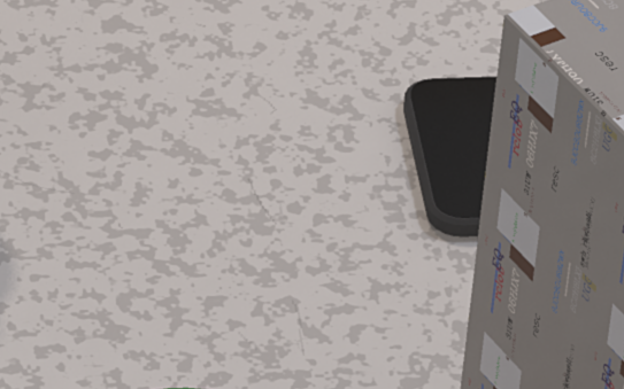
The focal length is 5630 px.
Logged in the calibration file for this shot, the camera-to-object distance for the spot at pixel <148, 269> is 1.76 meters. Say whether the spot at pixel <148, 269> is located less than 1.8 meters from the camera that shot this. yes
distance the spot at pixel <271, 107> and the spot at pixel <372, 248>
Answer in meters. 0.07 meters
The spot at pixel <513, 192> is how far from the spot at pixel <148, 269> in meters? 0.17 meters
